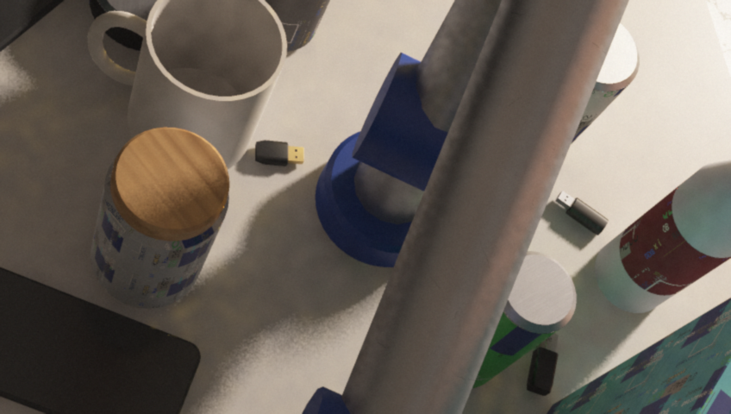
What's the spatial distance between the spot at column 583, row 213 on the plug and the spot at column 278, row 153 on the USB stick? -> It comes to 0.237 metres.
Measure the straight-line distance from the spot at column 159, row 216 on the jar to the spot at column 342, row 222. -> They're about 0.174 metres apart.
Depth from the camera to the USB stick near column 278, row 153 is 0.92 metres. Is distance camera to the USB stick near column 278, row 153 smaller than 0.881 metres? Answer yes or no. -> no
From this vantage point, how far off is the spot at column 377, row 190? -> 0.86 metres from the camera.
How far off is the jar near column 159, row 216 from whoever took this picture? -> The depth is 0.727 metres.
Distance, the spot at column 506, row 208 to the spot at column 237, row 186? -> Straight line: 0.363 metres.
